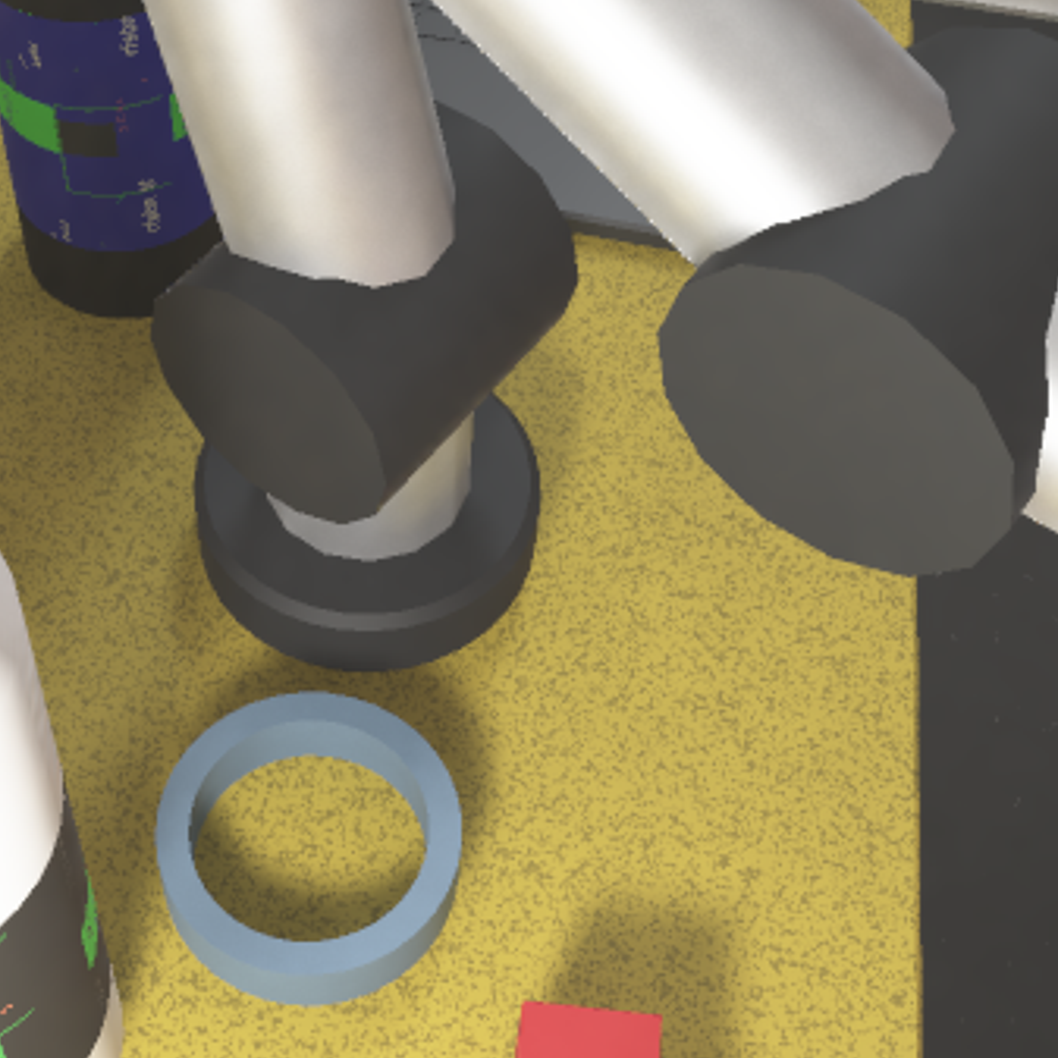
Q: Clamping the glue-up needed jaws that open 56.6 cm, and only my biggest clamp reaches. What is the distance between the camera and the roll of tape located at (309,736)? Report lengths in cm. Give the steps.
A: True size ≈ 9.4 cm
Edge pixels: (158, 849), (459, 849)
Size in pixels = 459 - 158 = 301 px
Focal length ≈ 2020 px
Distance = focal length × true size / size in pixels = 2020 × 9.4 / 301 = 63.1 cm
